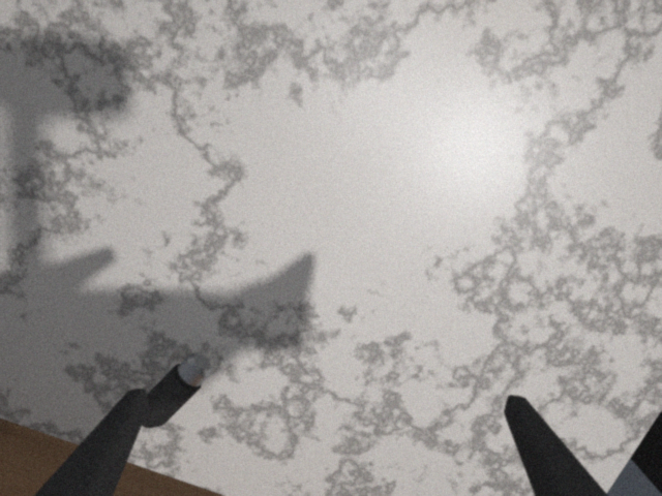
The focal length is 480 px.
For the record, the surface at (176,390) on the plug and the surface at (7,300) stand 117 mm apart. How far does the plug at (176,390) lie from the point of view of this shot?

~279 mm

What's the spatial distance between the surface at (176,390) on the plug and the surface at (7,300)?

117 mm

